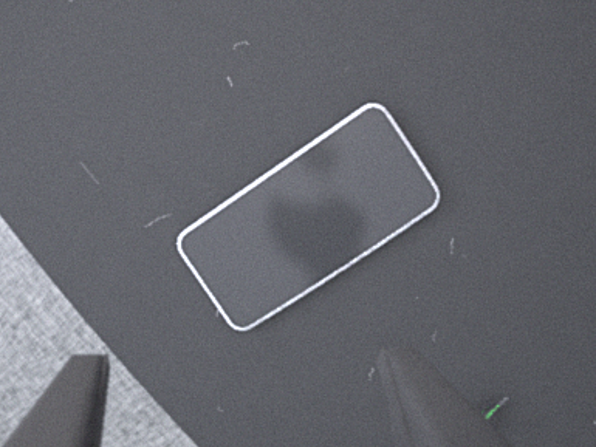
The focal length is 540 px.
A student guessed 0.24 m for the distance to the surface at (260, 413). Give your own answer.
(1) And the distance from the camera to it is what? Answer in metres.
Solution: 0.33 m
